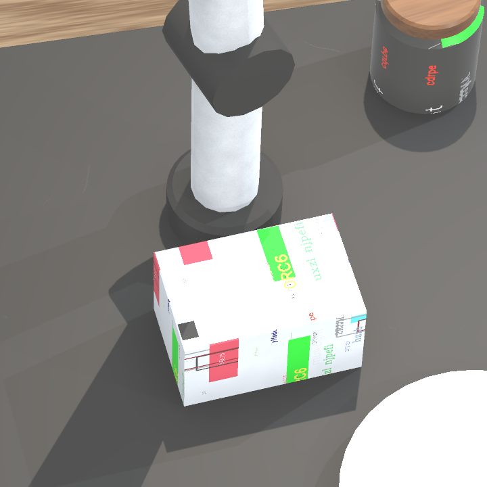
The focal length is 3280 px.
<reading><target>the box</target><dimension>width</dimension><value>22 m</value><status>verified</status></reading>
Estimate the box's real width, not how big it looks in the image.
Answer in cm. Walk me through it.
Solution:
22 m can't be right, so I'll go by the picture.
Distance: about 216.7 cm
Edge pixels: (161, 331), (357, 287)
Apparent span = sqrt((357 - 161)^2 + (331 - 287)^2) = 201 px
True span = distance * apparent span / focal length = 216.7 * 201 / 3280 = 13.3 cm
